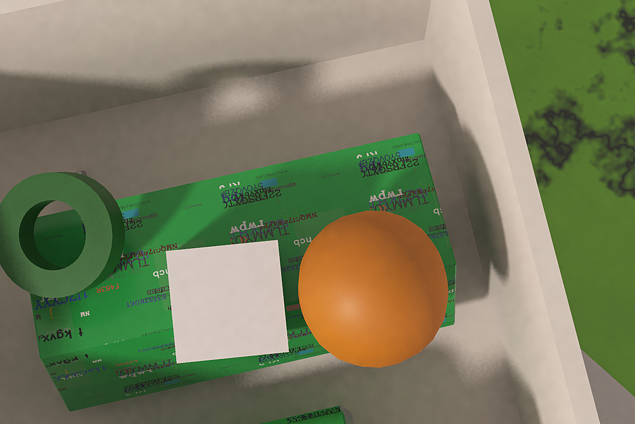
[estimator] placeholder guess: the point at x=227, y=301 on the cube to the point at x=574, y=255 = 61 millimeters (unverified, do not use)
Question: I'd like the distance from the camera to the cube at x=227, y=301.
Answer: About 770 millimeters.

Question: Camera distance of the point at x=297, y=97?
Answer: About 921 millimeters.

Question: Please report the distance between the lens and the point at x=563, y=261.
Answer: About 906 millimeters.

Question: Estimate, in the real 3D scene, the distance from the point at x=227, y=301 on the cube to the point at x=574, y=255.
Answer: About 221 millimeters.

